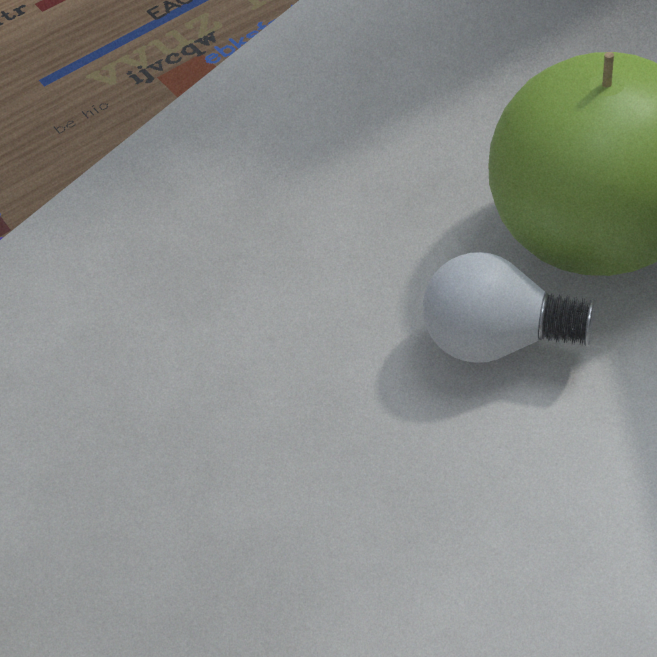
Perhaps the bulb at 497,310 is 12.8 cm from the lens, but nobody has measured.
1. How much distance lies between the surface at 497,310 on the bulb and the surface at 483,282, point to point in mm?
8 mm
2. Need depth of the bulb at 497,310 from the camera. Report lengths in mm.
302 mm
